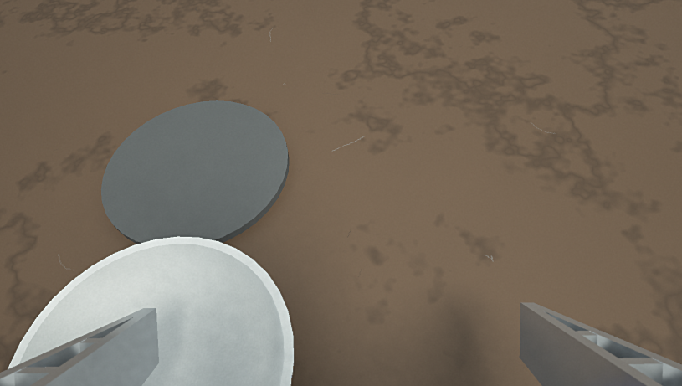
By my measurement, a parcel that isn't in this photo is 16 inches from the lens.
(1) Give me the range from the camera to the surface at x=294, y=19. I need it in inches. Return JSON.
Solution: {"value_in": 11.4}
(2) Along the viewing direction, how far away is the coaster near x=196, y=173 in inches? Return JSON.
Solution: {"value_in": 8.5}
